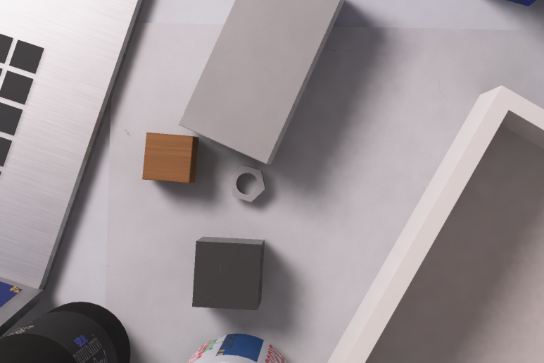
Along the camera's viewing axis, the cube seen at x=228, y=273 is 23 inches out.
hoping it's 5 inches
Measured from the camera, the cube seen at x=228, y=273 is 23 inches away.
